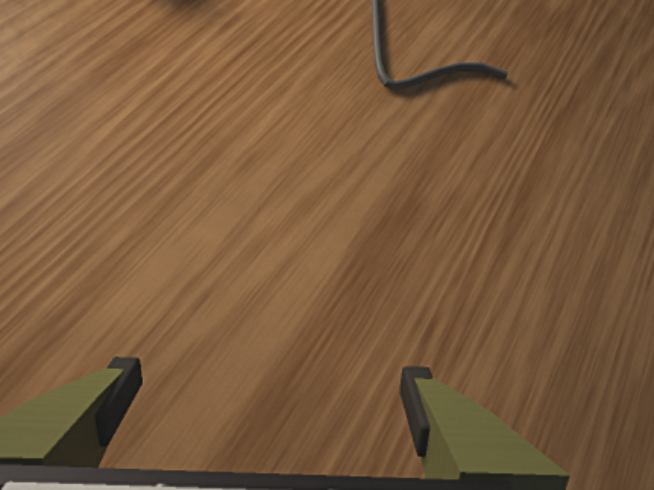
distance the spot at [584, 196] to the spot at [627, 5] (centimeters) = 25.6
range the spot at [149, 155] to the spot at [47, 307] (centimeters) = 10.7
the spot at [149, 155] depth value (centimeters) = 28.8
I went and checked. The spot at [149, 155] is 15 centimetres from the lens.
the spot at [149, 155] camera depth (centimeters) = 15
